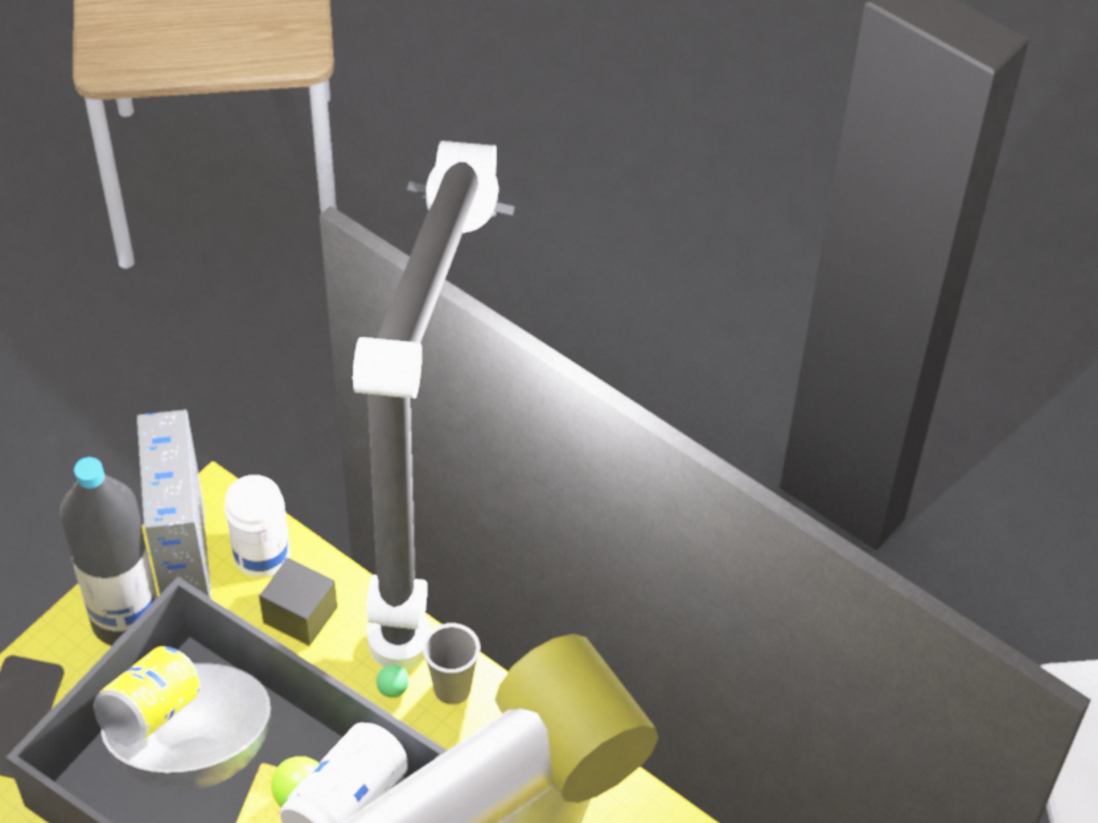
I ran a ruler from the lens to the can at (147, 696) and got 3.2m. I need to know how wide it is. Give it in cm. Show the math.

Depth = 320.0 cm, as given
Endpoints: (127, 672), (167, 721)
Size in pixels = √((167 - 127)² + (721 - 672)²) = 63 px
Focal length ≈ 2380 px
Actual size = depth × size in pixels / focal length = 320.0 × 63 / 2380 = 8.5 cm
